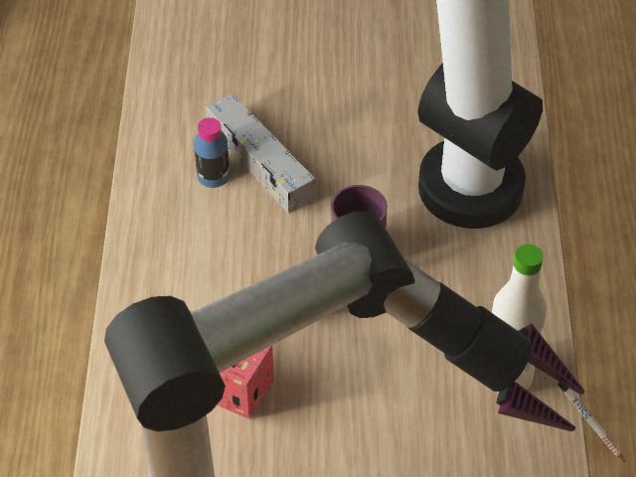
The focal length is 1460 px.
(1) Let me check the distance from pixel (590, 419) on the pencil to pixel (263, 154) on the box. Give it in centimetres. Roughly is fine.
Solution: 65
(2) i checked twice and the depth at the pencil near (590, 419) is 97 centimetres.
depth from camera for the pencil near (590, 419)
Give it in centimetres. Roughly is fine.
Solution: 97
